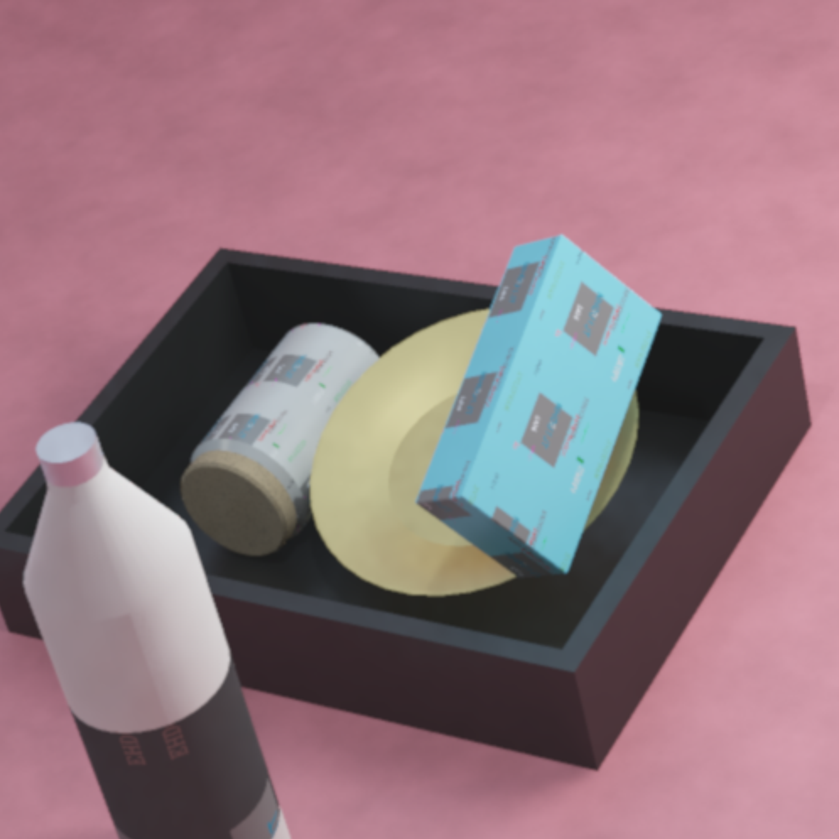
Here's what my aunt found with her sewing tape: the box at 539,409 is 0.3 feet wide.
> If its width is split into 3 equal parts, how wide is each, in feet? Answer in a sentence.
That comes to 0.1 feet.
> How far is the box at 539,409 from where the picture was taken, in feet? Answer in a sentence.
That's 5.4 feet.
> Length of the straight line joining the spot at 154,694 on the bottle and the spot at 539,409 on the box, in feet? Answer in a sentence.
I get 1 foot.
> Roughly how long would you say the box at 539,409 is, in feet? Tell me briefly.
0.6 feet.
